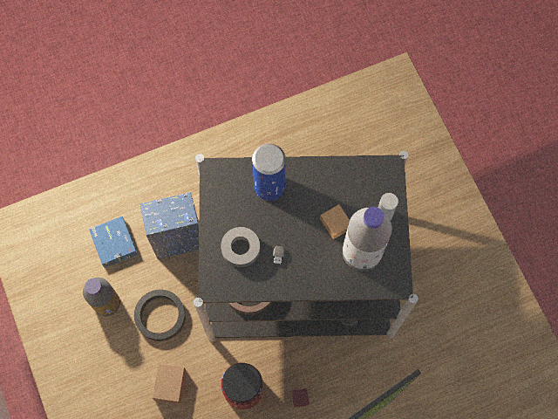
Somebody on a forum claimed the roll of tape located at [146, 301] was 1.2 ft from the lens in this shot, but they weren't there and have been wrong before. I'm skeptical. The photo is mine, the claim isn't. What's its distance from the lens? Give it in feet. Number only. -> 5.9
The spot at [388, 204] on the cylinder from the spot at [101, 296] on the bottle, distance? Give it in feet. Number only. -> 1.9
